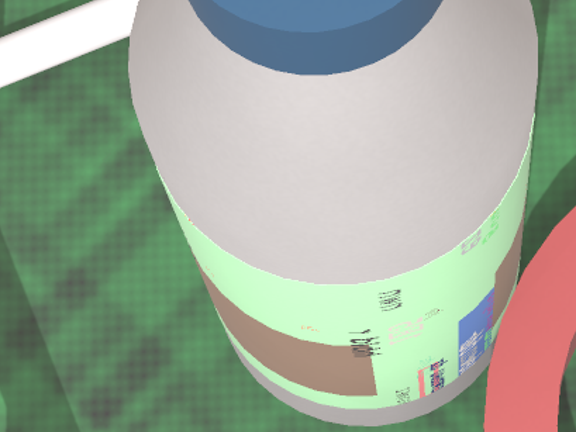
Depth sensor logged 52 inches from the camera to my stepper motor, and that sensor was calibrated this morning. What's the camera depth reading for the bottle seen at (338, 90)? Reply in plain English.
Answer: I'd say 10 inches.
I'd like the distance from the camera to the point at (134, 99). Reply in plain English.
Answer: Its depth is about 11.1 inches.
